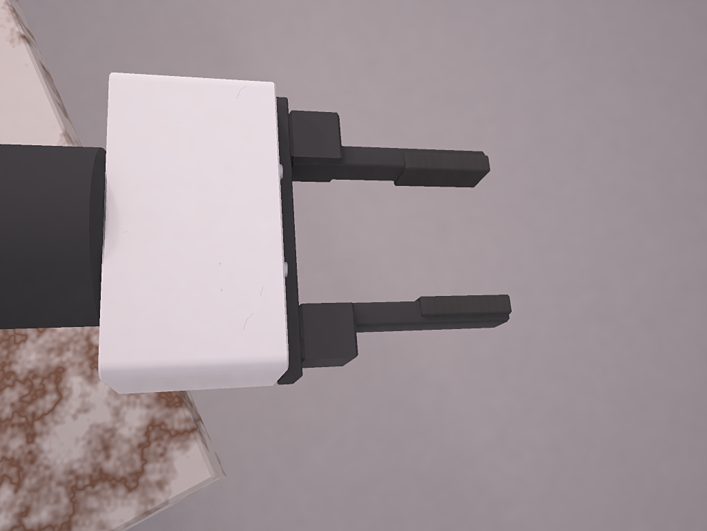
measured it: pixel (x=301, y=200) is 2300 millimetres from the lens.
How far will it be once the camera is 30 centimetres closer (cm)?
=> 200
